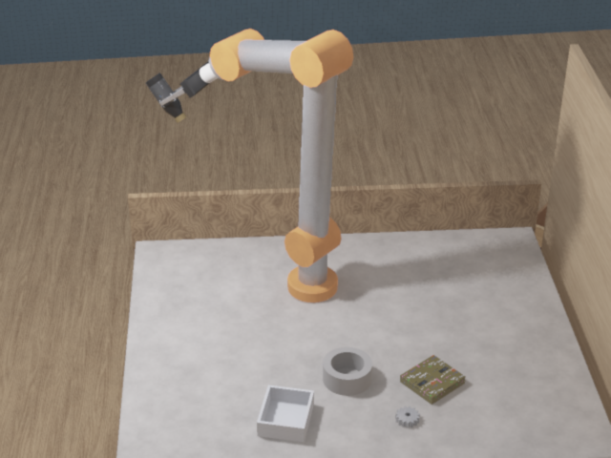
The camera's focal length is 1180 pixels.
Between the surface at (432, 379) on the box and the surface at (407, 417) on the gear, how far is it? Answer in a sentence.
The Euclidean distance from the surface at (407, 417) on the gear to the surface at (432, 379) on the box measures 0.4 feet.
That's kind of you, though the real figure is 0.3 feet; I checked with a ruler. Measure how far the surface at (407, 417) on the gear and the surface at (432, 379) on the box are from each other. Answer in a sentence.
The direct distance between the surface at (407, 417) on the gear and the surface at (432, 379) on the box works out to 0.3 feet.
